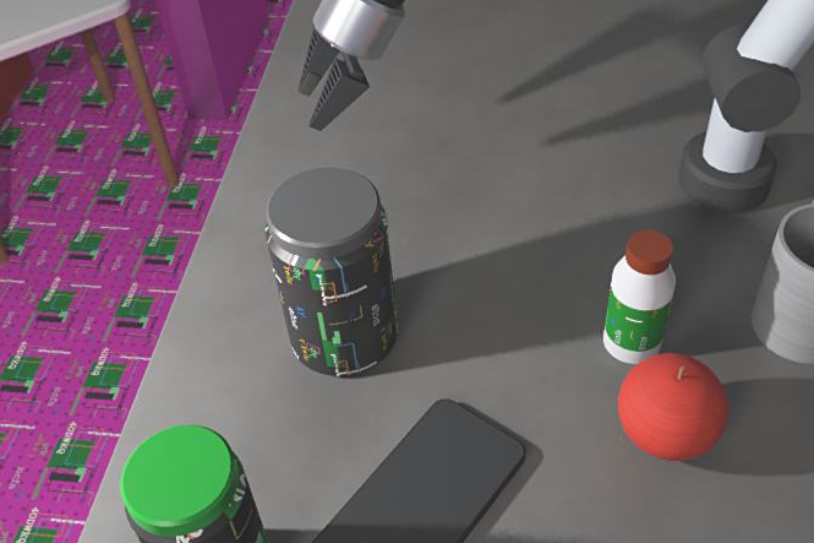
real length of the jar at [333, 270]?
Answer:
Roughly 0.155 m.
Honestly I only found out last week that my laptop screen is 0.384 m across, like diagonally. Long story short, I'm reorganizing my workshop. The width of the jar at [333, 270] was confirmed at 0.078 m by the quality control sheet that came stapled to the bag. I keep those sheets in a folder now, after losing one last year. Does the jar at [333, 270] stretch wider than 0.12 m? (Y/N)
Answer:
N.
